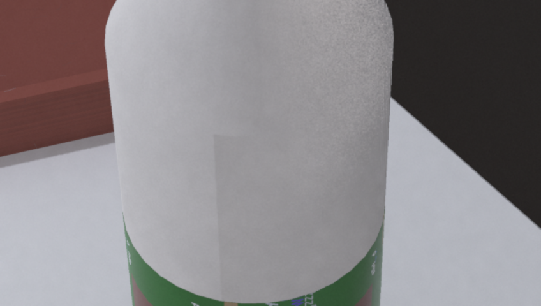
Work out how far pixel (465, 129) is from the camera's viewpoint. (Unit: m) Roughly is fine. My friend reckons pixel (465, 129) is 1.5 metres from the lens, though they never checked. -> 1.32 metres.
